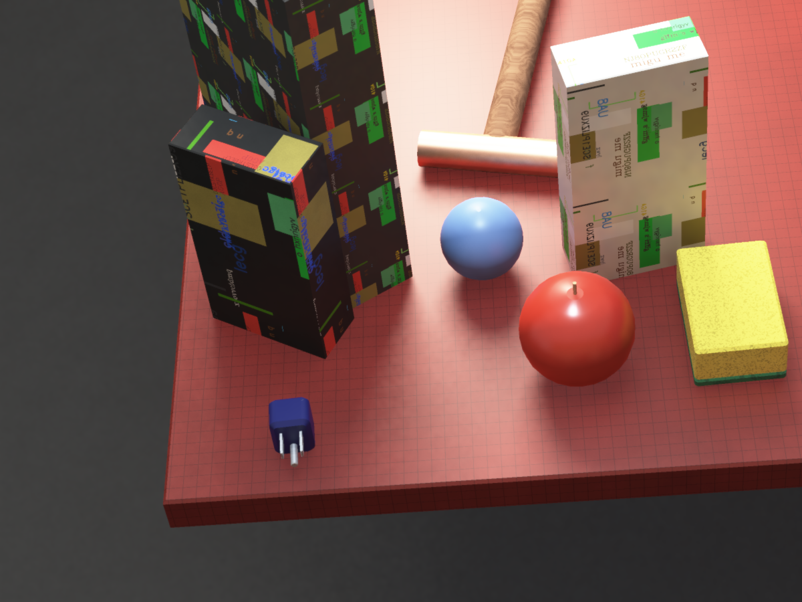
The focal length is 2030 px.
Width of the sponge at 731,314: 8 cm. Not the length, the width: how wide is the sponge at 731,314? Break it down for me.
Actual span ≈ 8.0 cm, as given
Answer: 8.0 cm
